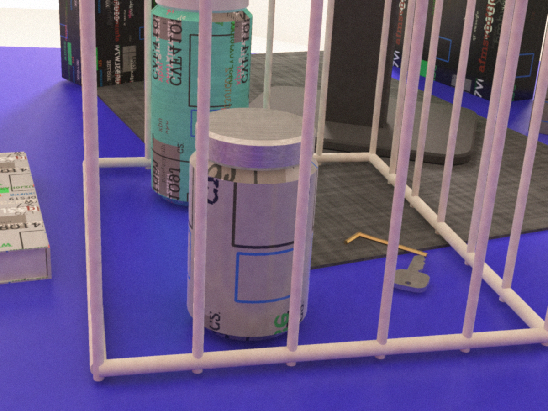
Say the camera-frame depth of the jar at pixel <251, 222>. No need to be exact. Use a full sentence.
The distance from the camera to the jar at pixel <251, 222> is 40 centimeters.
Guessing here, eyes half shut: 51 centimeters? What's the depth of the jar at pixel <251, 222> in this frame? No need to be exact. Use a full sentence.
The z-distance from the camera to the jar at pixel <251, 222> is 40 centimeters.
